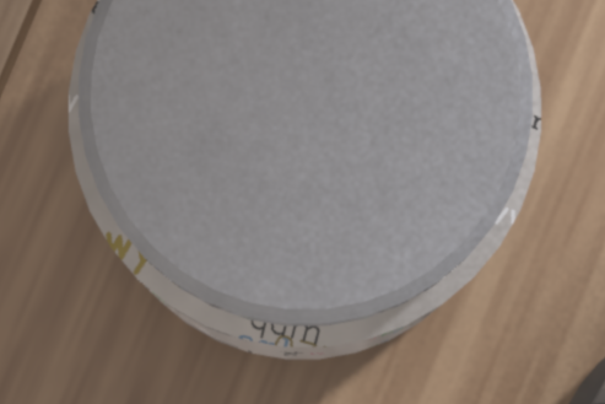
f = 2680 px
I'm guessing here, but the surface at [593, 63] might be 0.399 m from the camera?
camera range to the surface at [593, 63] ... 0.492 m
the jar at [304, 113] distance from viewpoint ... 0.393 m
